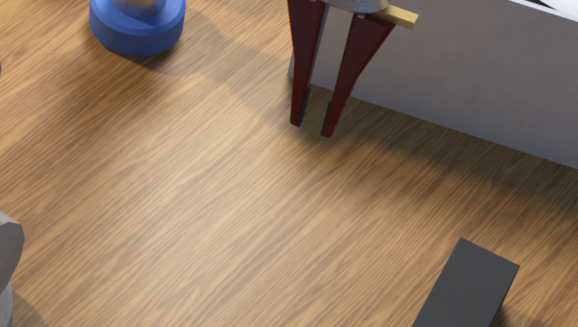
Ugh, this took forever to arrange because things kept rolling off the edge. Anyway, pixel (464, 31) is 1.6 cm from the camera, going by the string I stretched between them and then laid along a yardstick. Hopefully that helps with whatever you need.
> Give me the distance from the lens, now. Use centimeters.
I think there's been a mix-up: it looks like 129.4 cm, not 1.6 cm.
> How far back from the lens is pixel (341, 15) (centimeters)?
roughly 132.1 cm
